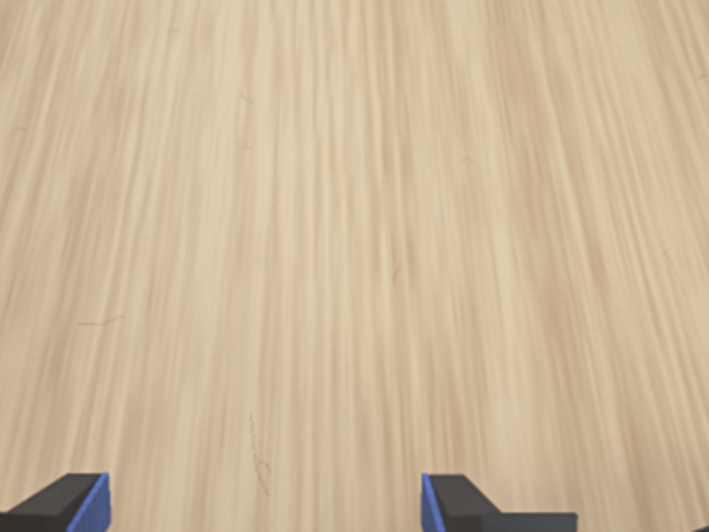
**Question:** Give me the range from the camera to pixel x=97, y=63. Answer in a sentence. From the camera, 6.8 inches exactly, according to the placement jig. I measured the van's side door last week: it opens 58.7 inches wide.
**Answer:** Relative to the camera, pixel x=97, y=63 sits at a depth of 6.8 inches.

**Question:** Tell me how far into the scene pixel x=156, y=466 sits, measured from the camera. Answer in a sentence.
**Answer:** The distance from the camera to pixel x=156, y=466 is 4.9 inches.

